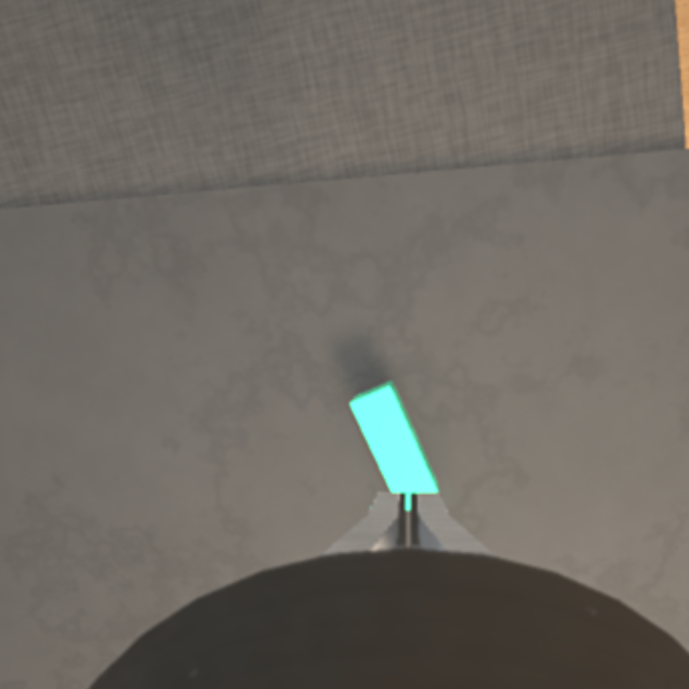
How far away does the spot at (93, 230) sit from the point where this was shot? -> 0.255 m
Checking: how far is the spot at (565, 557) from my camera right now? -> 0.227 m
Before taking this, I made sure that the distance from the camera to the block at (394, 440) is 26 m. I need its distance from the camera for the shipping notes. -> It looks closer to 0.219 m, so I'd double-check that 26 m.
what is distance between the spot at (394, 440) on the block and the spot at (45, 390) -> 0.18 m
